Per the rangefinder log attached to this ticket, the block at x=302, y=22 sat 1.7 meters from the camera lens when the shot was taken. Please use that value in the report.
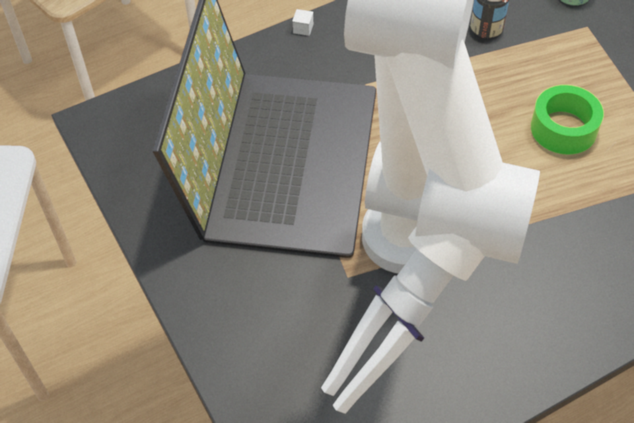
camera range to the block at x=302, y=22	1.7 meters
